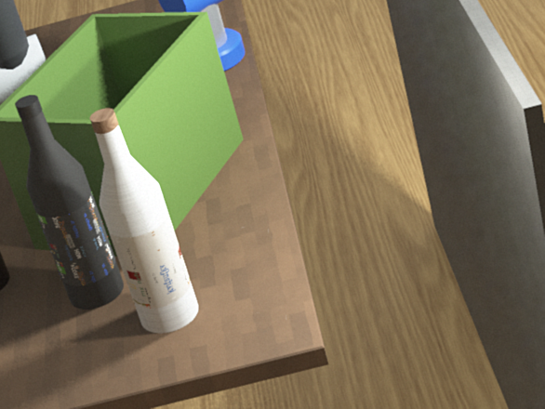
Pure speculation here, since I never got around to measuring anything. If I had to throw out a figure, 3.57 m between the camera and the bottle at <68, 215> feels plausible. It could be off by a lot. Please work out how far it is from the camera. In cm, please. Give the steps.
Real size ≈ 7.3 cm
Opposite edges: (36, 211), (90, 191)
Size in pixels = √((90 - 36)² + (211 - 191)²) = 58 px
Focal length ≈ 1380 px
Distance = focal length × real size / size in pixels = 1380 × 7.3 / 58 = 173.7 cm
